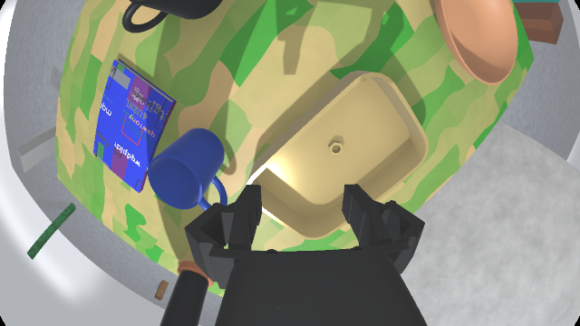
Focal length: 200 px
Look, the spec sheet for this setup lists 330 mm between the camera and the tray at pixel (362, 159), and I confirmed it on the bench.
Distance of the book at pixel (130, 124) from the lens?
About 286 mm.
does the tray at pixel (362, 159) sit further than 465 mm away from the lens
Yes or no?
No.
